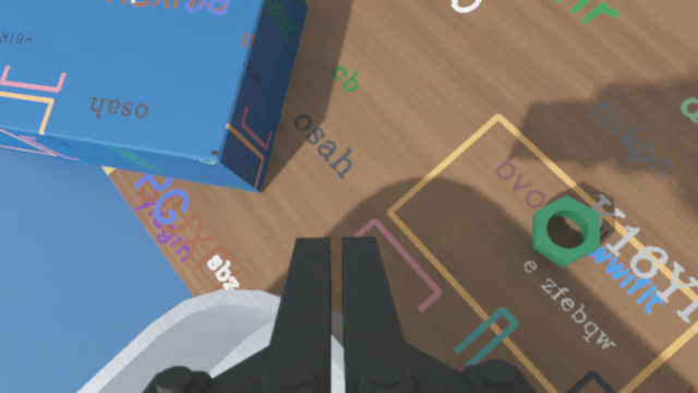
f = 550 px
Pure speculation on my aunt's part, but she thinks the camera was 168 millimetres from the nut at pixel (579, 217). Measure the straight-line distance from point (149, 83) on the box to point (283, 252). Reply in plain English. approx 75 millimetres
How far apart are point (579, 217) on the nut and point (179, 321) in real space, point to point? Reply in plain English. approx 127 millimetres
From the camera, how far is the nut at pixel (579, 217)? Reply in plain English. Depth: 179 millimetres.
